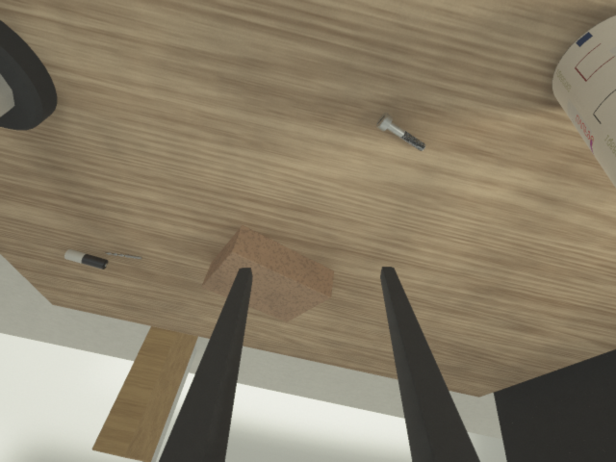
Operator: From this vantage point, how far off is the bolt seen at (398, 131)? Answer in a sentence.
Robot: It's 22.3 cm away.
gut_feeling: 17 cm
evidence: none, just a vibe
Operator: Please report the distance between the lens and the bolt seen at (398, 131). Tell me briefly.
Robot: Roughly 22.3 cm from the viewpoint.
